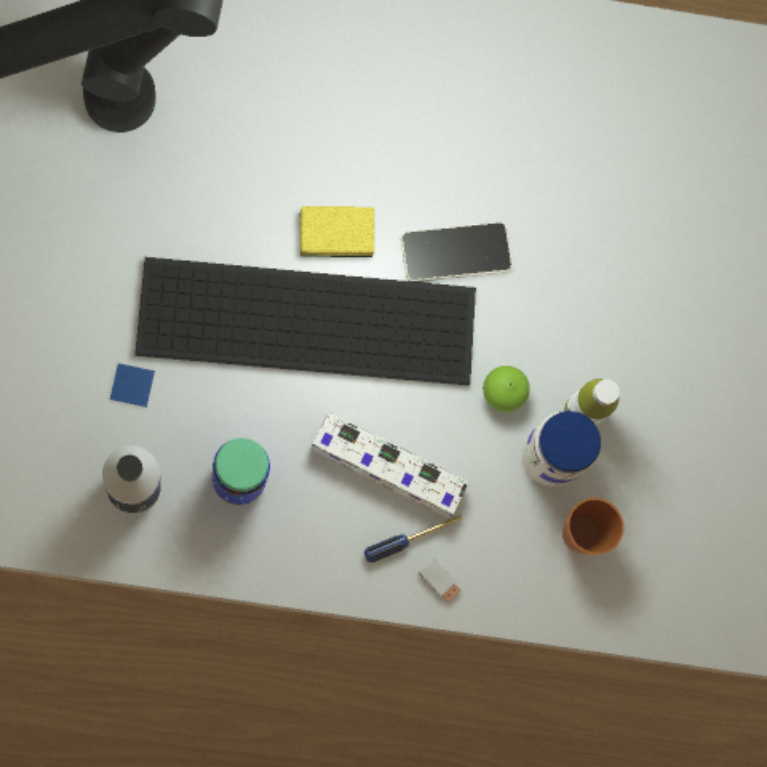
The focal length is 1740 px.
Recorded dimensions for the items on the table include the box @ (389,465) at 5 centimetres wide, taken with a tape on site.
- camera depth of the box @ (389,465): 217 centimetres
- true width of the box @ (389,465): 5 centimetres
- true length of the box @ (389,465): 19 centimetres
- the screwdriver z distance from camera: 217 centimetres
